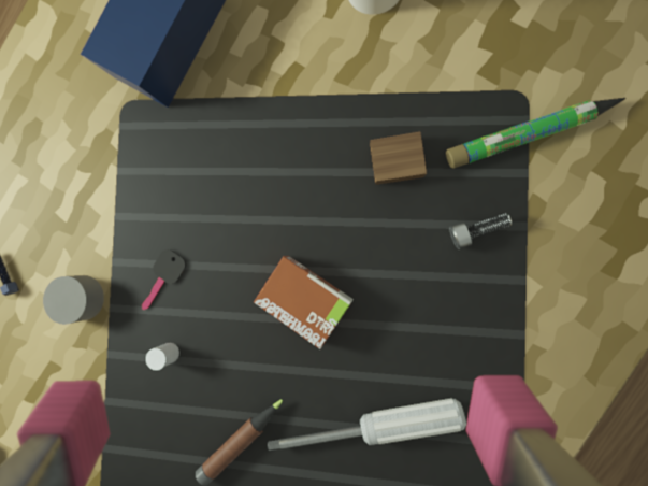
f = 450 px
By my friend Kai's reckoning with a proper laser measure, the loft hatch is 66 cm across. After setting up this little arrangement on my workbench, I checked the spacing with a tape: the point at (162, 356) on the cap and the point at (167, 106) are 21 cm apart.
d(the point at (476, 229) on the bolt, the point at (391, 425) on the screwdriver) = 16 cm
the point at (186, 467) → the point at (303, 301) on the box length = 18 cm
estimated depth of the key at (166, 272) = 38 cm
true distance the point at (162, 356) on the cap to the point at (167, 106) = 21 cm
